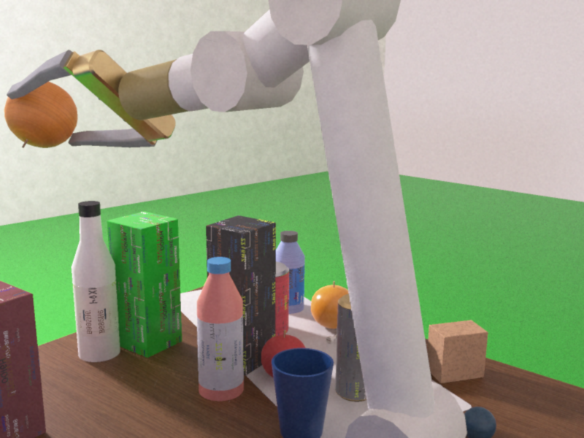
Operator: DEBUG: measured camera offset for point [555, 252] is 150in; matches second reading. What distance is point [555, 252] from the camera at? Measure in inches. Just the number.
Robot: 150
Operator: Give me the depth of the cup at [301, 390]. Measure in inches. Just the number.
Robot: 29.7
